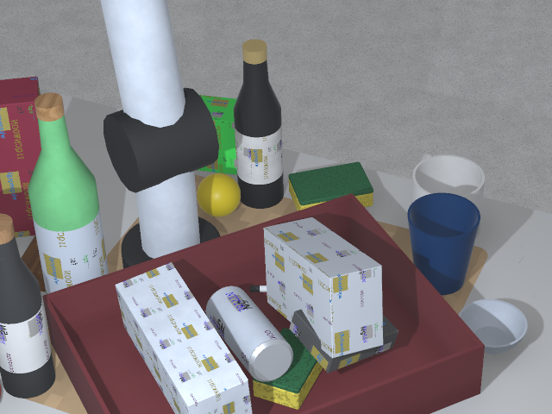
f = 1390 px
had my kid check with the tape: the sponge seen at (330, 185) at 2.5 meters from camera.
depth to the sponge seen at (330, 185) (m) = 2.5
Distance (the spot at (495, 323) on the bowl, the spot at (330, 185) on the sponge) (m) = 0.4
